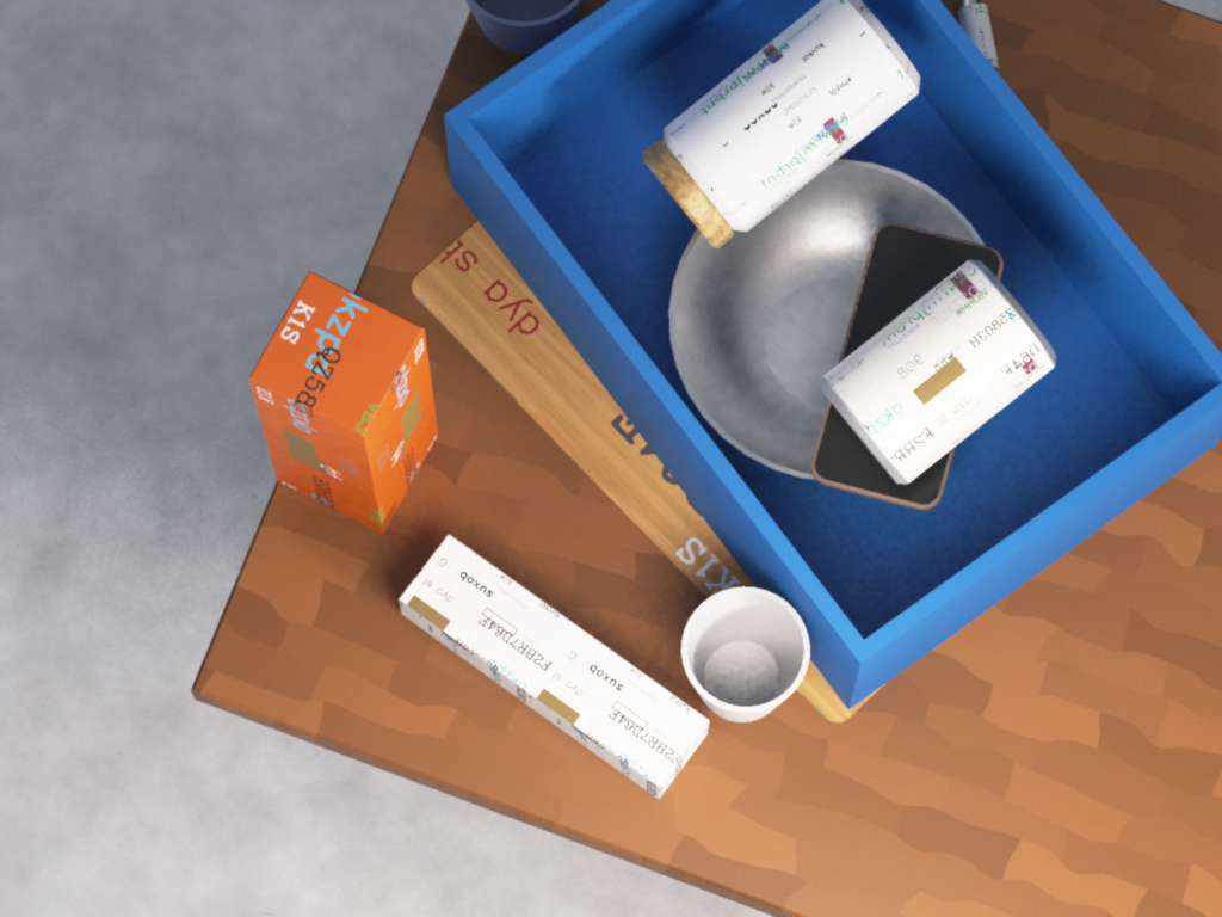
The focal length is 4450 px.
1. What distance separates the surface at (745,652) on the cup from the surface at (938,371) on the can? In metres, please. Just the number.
0.21
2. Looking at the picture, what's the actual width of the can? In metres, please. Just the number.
0.07
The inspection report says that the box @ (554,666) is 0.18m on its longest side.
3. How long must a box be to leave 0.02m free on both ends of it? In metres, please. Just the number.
0.22
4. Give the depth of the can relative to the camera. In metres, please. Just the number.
2.37
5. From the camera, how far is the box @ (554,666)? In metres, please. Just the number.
2.44
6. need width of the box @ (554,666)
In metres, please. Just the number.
0.05
